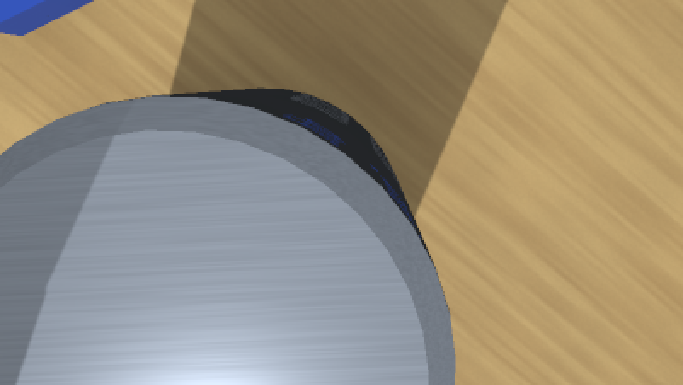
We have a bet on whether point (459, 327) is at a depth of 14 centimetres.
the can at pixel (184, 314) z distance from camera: 8.9 centimetres
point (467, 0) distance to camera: 18.9 centimetres
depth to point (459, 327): 20.3 centimetres
